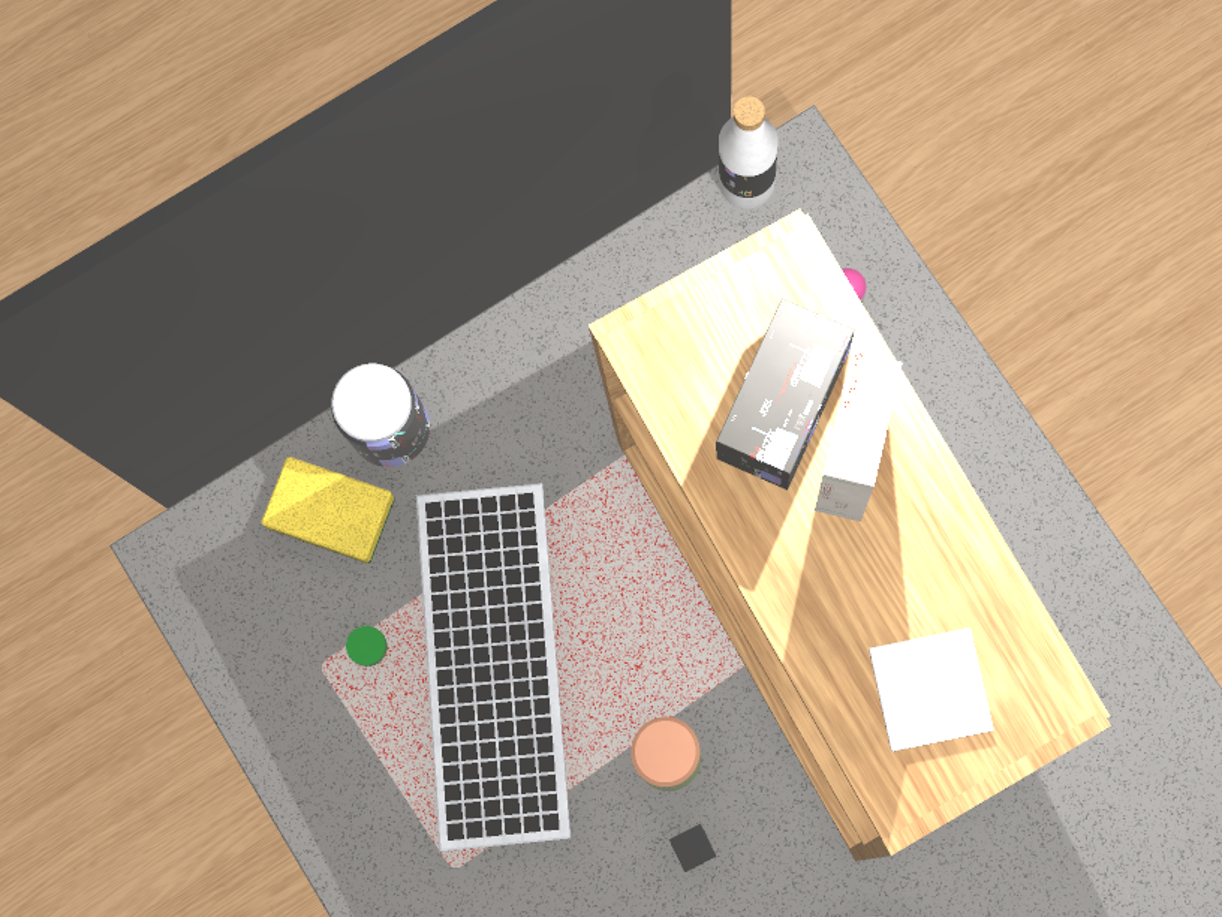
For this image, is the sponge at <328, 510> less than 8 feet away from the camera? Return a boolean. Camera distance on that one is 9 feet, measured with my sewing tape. false
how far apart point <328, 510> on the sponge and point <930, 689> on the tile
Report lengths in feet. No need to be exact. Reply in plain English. It comes to 3 feet.
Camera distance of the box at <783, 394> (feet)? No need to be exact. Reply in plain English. Depth: 7 feet.
